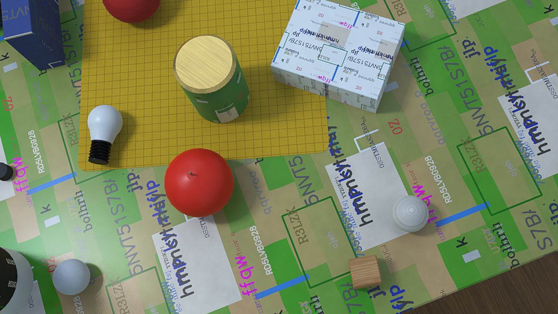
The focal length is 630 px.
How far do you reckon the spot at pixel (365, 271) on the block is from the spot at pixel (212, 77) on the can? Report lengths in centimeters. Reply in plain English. It's about 27.9 centimeters.
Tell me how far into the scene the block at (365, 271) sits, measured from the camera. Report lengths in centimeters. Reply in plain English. The block at (365, 271) sits about 70.9 centimeters away.
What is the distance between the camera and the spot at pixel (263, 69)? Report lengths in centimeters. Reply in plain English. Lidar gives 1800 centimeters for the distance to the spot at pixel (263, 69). I think there's been a mix-up: it looks like 82.5 centimeters, not 1800 centimeters.
